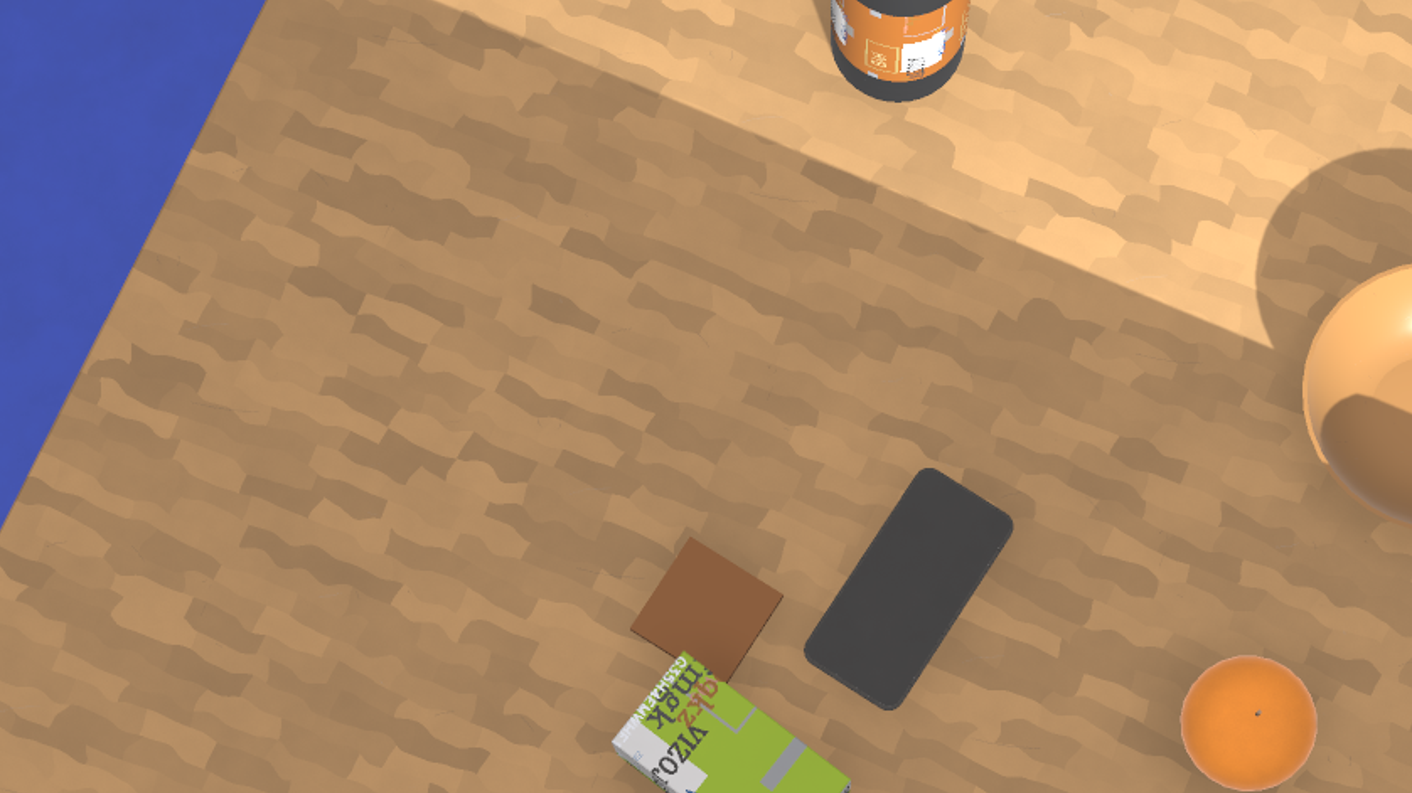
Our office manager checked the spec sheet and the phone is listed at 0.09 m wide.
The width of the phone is 0.09 m.
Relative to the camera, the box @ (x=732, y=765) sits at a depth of 2.45 m.
